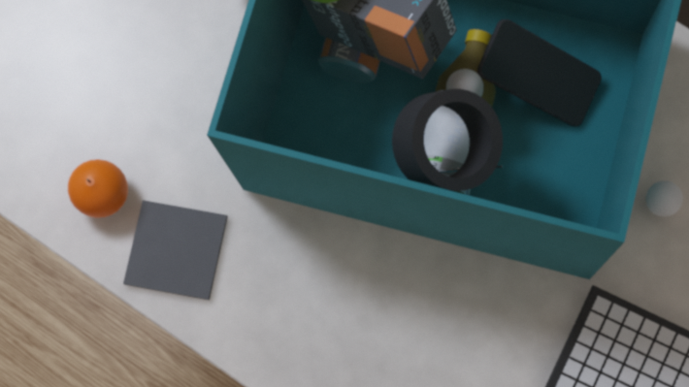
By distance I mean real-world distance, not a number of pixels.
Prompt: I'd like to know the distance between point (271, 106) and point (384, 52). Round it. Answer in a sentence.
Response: The vector from point (271, 106) to point (384, 52) has a length of 17 cm.

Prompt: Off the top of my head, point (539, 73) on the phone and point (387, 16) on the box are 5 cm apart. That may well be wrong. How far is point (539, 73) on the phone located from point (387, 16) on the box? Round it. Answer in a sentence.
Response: A straight line from point (539, 73) on the phone to point (387, 16) on the box would be 21 cm long.

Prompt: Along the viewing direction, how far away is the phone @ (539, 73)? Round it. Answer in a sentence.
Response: The phone @ (539, 73) has a depth from the camera of 124 cm.

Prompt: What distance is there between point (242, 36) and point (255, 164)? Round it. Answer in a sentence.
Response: A straight line from point (242, 36) to point (255, 164) would be 13 cm long.

